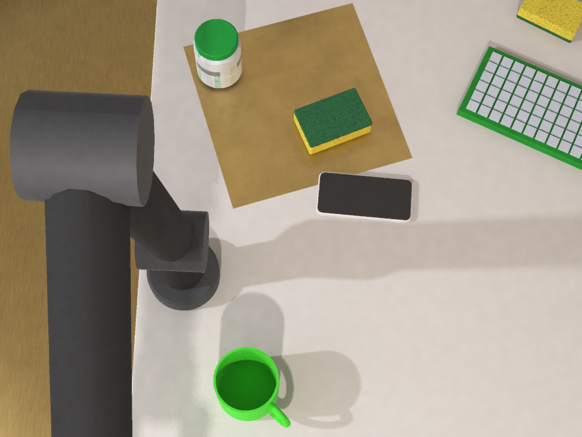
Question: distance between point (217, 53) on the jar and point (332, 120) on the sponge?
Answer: 0.7 feet.

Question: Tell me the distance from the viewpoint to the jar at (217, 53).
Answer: 4.3 feet.

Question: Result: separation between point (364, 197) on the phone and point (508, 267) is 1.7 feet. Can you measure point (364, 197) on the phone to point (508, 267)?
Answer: 1.7 feet.

